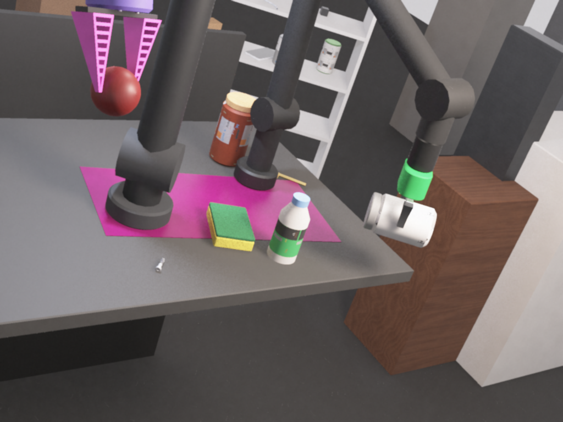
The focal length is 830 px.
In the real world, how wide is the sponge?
0.08m
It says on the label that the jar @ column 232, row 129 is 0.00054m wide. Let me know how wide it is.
Roughly 0.07m. The 0.00054m figure must have the wrong number or unit.
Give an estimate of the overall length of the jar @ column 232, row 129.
0.15m
